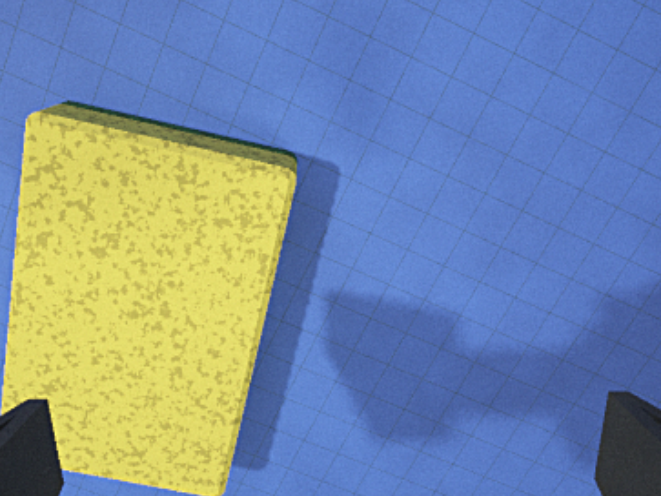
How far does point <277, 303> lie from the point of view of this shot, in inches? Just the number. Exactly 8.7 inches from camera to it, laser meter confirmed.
8.7

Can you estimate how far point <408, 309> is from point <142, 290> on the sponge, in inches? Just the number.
3.5

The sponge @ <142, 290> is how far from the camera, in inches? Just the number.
7.4

